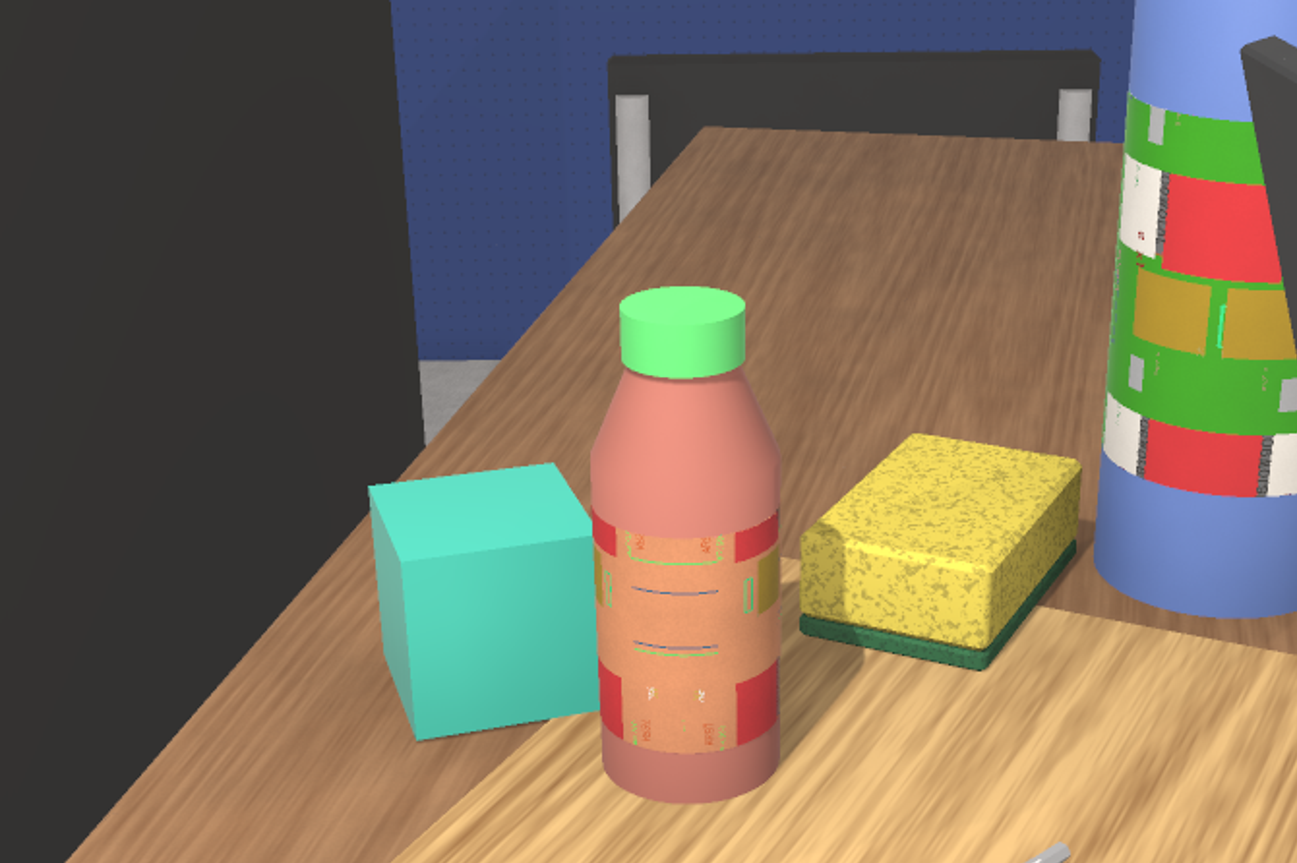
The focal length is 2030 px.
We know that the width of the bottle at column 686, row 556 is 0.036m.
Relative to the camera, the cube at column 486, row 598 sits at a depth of 0.423m.
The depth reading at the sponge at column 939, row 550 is 0.456m.
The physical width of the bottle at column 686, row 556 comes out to 0.036m.
